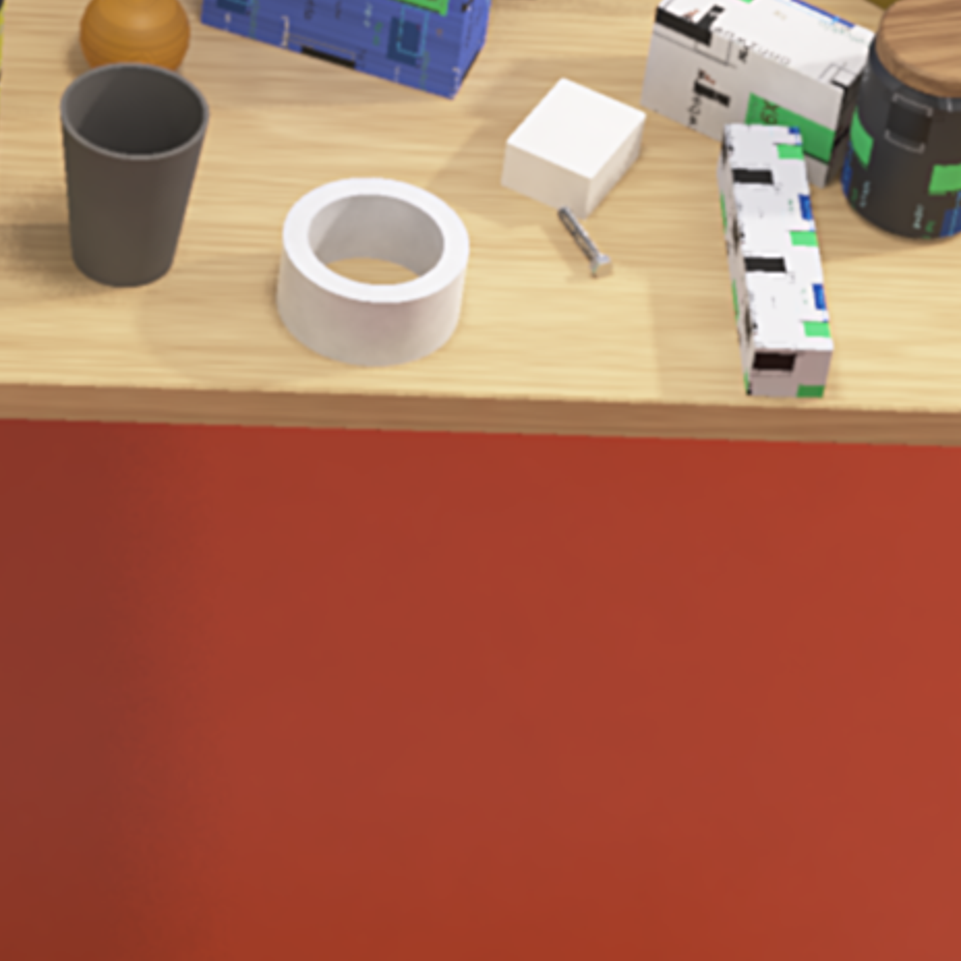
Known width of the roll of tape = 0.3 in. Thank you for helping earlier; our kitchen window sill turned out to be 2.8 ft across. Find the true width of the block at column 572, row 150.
About 0.2 ft
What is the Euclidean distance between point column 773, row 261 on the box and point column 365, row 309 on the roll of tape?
About 0.8 ft
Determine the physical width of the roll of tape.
0.3 in can't be right. It looks like about 0.3 ft.
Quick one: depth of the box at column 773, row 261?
About 8.8 ft
